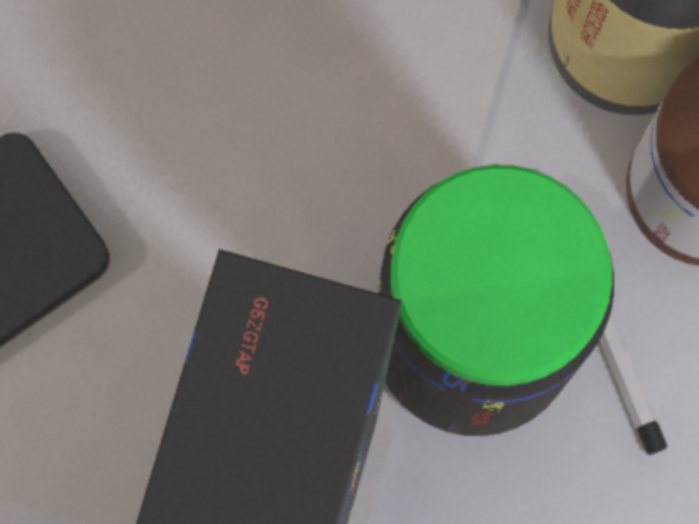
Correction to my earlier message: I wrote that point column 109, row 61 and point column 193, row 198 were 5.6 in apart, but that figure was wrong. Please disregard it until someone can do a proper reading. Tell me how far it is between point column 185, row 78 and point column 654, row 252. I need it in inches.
Approx. 7.9 in
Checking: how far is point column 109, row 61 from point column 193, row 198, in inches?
Approx. 2.6 in
